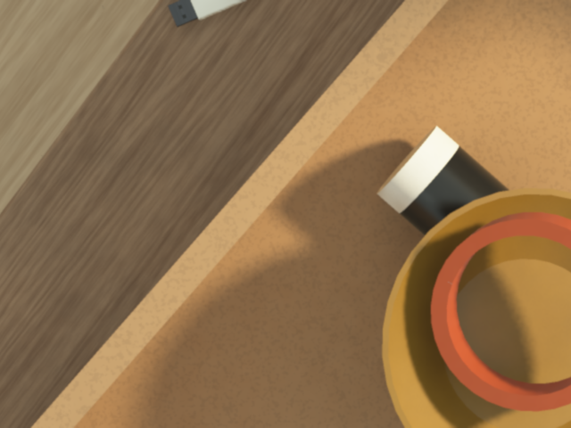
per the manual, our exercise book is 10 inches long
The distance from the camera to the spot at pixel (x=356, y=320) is 35 inches.
